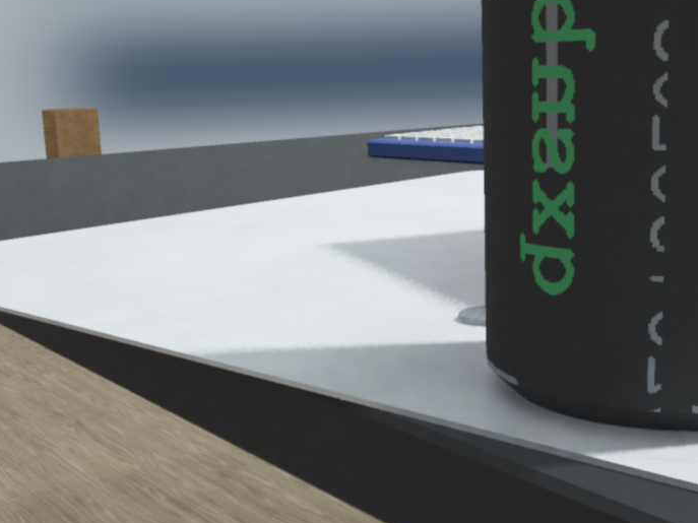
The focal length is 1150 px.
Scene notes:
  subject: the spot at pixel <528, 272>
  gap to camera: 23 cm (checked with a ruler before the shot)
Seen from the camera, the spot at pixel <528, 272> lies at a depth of 23 cm.
